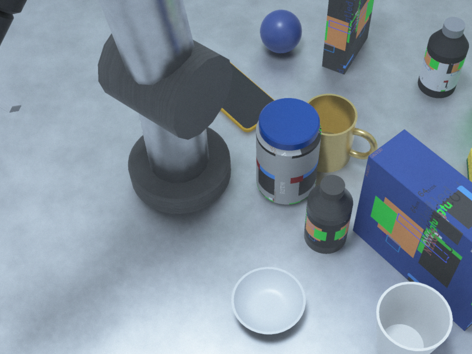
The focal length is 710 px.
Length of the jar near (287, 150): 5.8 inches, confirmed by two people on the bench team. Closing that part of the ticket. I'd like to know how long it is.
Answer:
5.8 inches.
